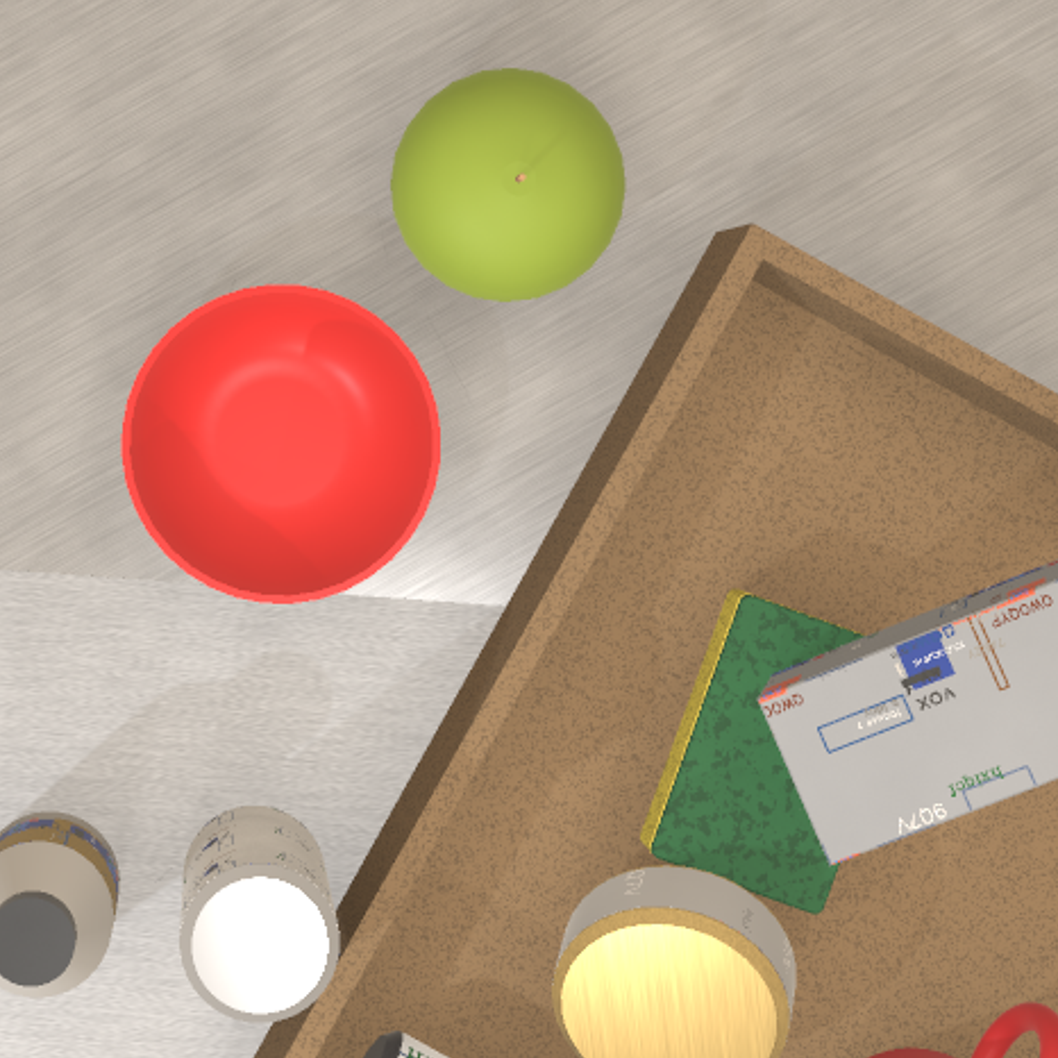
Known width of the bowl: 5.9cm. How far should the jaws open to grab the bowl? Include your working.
Physical size = 5.9 cm (given)
No estimate is needed, so the answer is 5.9 cm.
